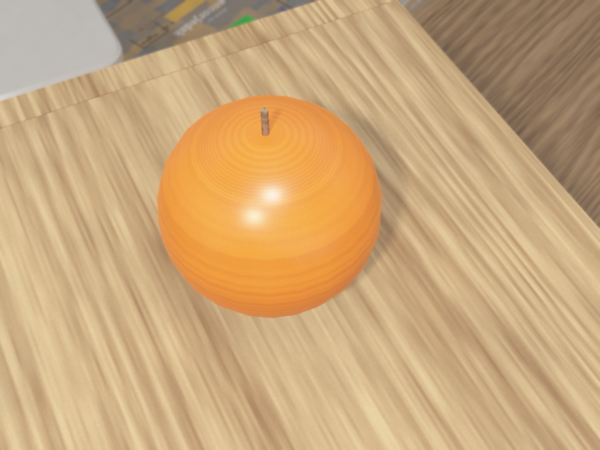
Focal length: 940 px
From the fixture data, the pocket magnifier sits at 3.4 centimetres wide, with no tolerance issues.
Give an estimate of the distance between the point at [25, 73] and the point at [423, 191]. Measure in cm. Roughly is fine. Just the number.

106

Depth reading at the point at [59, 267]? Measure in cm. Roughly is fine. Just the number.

35

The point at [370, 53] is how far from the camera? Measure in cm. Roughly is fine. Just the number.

43

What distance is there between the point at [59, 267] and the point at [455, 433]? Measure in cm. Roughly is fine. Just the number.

16

